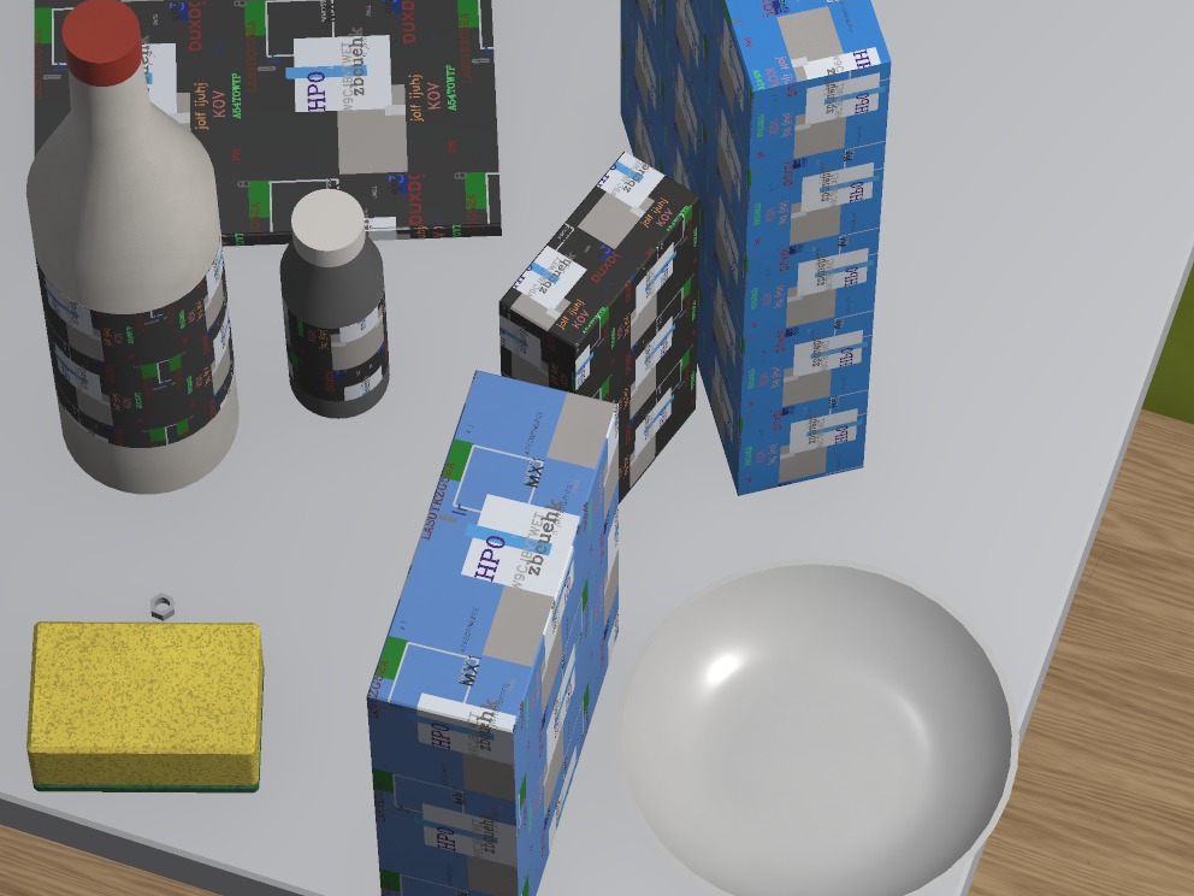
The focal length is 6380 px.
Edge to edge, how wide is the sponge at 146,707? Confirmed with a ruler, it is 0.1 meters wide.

The stated value is 0.1 meters.

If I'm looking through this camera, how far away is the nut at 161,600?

It's 2.82 meters away.

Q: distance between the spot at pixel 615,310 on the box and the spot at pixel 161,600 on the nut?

It comes to 0.27 meters.

